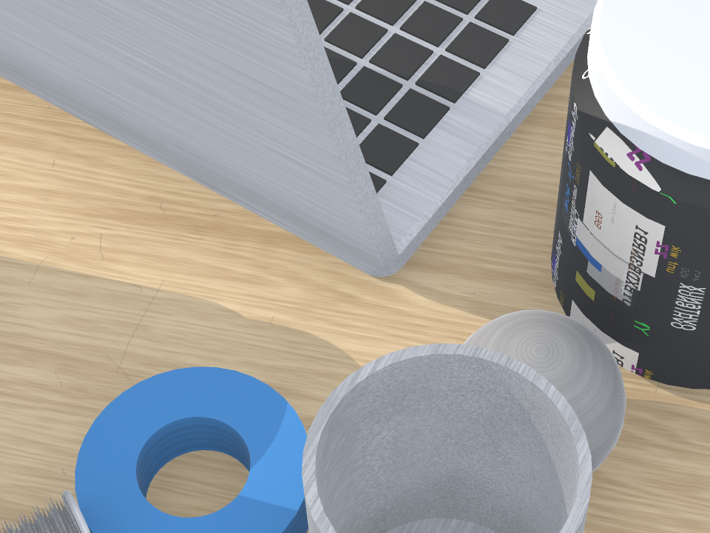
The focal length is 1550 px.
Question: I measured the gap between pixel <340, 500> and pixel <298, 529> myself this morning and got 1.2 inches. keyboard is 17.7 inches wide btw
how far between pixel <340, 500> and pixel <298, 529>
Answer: 1.2 inches.

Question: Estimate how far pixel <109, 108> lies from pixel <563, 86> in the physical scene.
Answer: 4.9 inches.

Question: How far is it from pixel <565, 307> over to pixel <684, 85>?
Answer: 3.2 inches.

